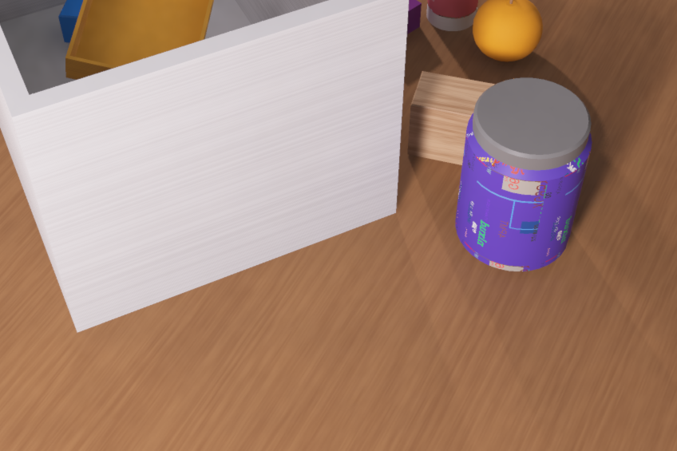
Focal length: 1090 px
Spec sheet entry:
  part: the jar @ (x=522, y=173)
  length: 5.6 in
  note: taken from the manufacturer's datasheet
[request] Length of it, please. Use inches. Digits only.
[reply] 5.6
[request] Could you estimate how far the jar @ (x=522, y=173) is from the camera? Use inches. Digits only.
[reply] 28.9
